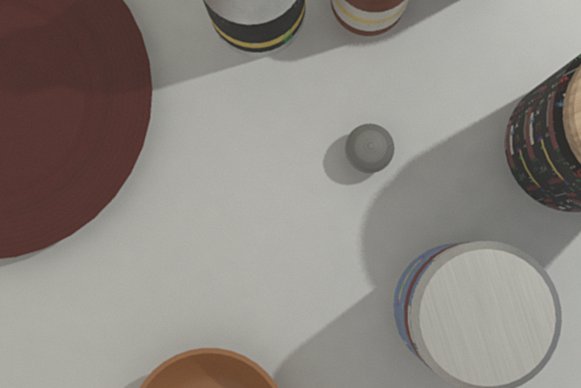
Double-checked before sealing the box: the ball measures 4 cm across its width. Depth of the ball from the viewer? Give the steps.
Physical span ≈ 4.0 cm (given)
Endpoints: (345, 148), (393, 148)
Apparent span = 393 - 345 = 48 px
Focal length ≈ 1040 px
Depth = focal length × physical span / apparent span = 1040 × 4.0 / 48 = 86.7 cm
